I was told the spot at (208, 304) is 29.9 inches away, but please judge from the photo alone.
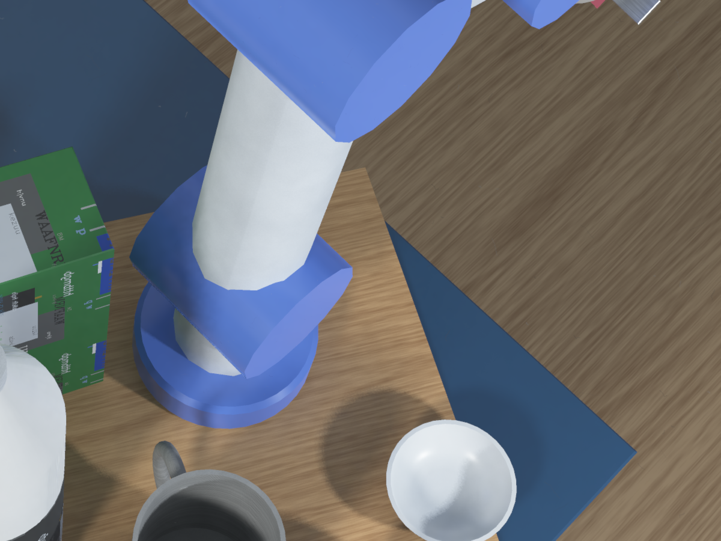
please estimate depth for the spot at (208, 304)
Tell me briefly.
40.6 inches.
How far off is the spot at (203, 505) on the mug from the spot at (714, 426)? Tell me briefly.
Straight line: 41.6 inches.
